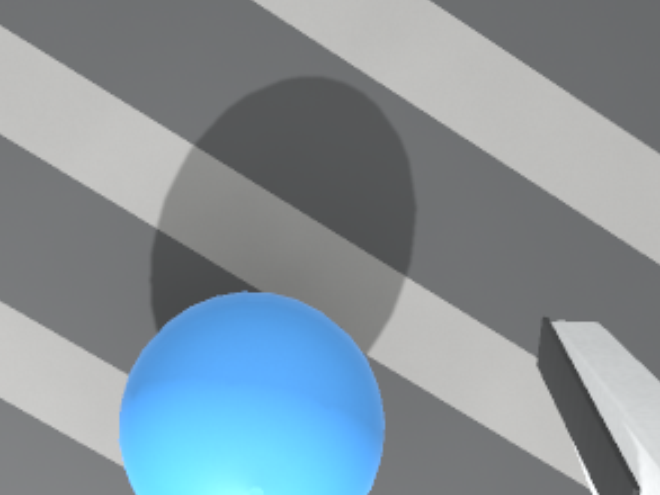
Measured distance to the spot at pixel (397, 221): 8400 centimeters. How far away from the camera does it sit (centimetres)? Roughly 28.9 centimeters. The 8400 centimeters figure must have the wrong number or unit.
